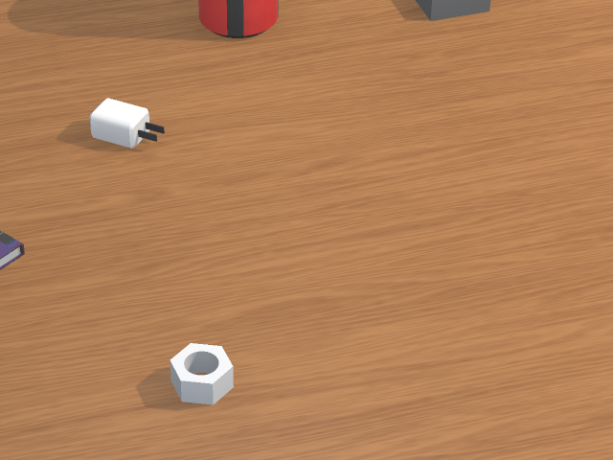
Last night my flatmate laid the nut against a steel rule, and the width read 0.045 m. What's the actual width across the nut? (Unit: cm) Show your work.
True span ≈ 4.5 cm (as stated)
There's nothing to calculate: the width is 4.5 cm.
